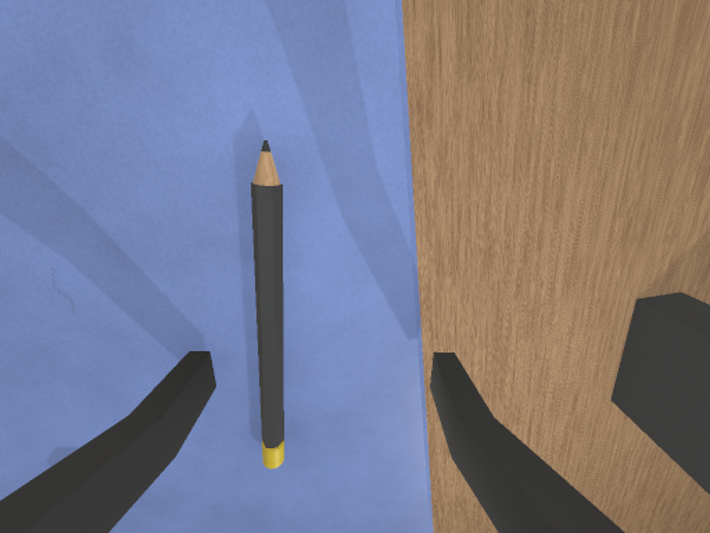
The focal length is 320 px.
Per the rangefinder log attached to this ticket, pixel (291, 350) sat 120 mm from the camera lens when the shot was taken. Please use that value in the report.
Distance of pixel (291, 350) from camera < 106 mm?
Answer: No.
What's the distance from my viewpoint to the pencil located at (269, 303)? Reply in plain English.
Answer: Along the camera's viewing axis, the pencil located at (269, 303) is 102 mm out.
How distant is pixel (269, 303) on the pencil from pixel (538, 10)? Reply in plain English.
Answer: A string stretched from pixel (269, 303) on the pencil to pixel (538, 10) would measure 1249 mm.
